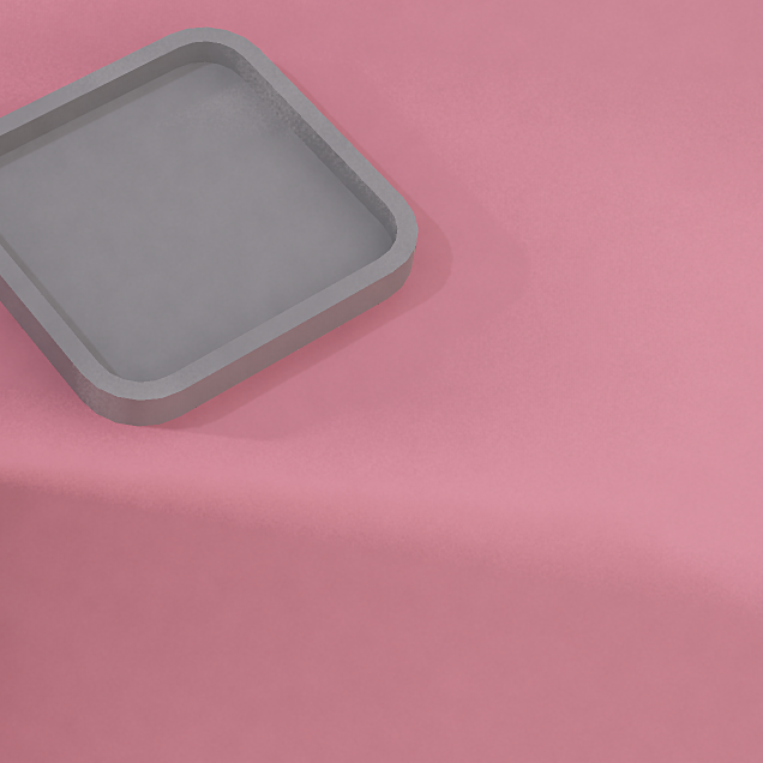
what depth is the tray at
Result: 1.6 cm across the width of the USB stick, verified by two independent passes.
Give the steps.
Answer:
True size ~ 9.9 cm
Edge pixels: (9, 311), (334, 127)
Size in pixels = sqrt((334 - 9)**2 + (311 - 127)**2) = 373 px
Focal length ~ 2350 px
Depth = focal length * true size / size in pixels = 2350 * 9.9 / 373 = 62.4 cm
